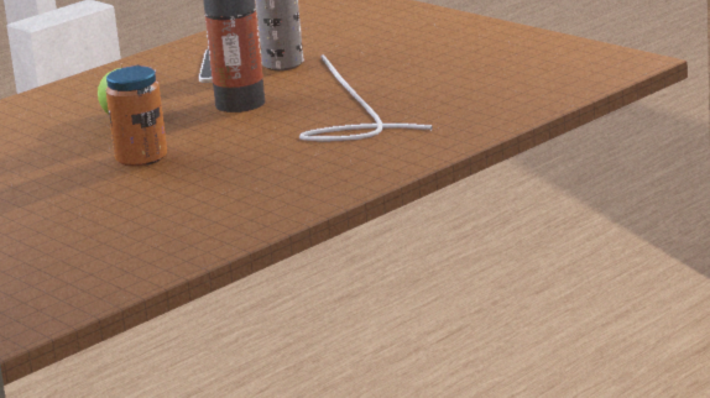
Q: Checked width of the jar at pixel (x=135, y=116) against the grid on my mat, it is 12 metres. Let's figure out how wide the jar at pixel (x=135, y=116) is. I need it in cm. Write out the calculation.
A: 12 metres can't be right, so I'll go by the picture.
Distance from the camera ~ 251.8 cm
Edges: (110, 119), (161, 112)
Apparent span = sqrt((161 - 110)**2 + (119 - 112)**2) = 51 px
Focal length ~ 1810 px
Physical span = distance from the camera * apparent span / focal length = 251.8 * 51 / 1810 = 7.1 cm
